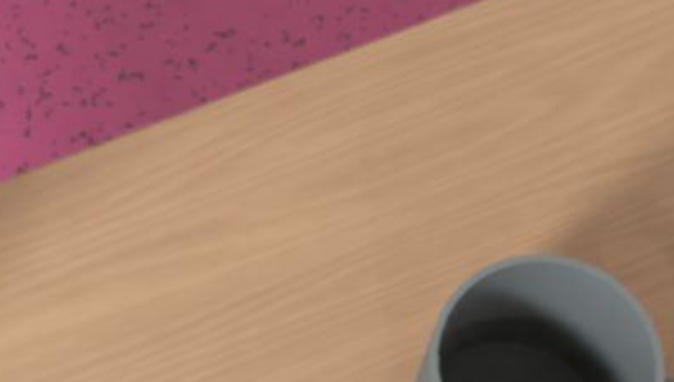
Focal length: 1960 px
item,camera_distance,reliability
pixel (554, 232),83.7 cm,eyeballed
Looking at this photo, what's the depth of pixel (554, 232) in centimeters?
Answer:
Roughly 81.6 cm from the viewpoint.
